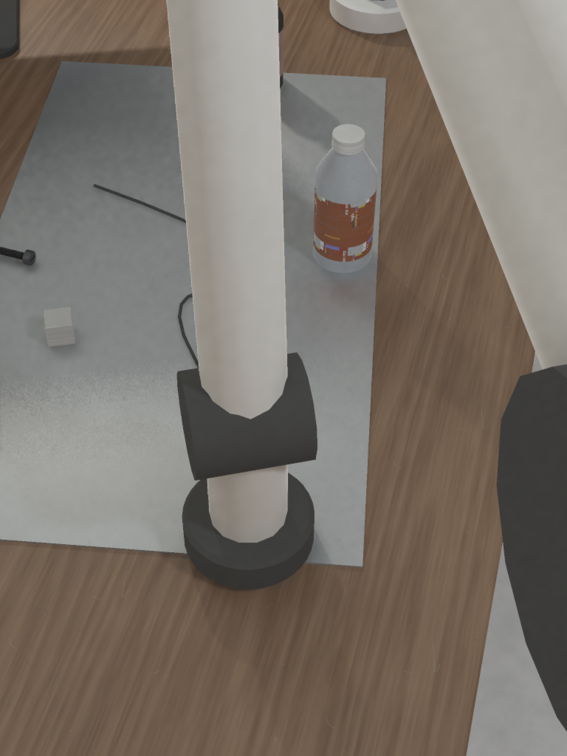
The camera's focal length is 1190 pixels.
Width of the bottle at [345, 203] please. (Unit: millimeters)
57
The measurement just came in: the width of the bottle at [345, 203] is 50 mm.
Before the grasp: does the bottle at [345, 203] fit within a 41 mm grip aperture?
nope
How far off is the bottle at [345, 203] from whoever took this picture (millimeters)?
968
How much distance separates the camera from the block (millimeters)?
947
